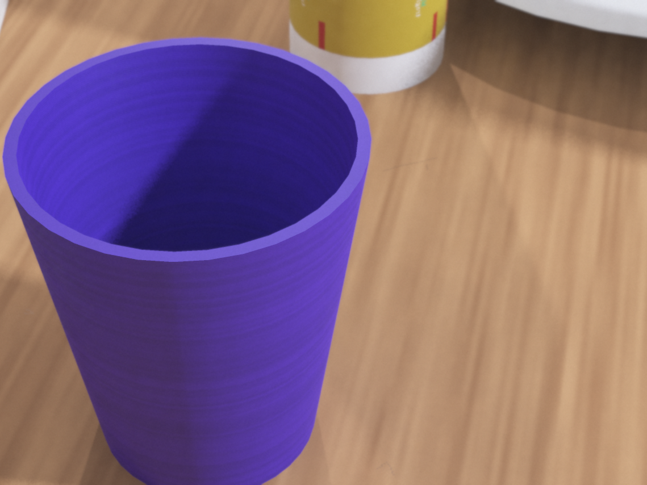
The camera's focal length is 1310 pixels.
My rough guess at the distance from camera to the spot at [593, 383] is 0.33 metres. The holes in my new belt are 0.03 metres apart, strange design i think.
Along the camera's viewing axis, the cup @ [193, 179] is 0.34 metres out.
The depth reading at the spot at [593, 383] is 0.36 metres.
